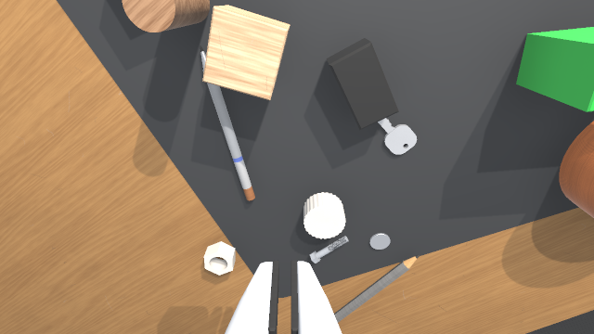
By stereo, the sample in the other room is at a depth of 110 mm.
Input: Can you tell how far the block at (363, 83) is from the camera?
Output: 198 mm.
